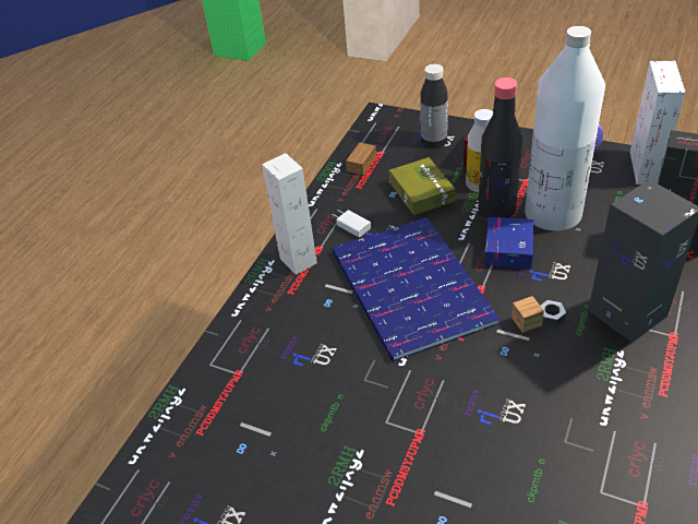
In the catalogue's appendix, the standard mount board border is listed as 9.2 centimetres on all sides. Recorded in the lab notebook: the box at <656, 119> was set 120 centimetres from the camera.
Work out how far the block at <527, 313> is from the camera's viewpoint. Depth: 106.7 centimetres.
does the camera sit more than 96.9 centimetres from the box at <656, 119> Yes.
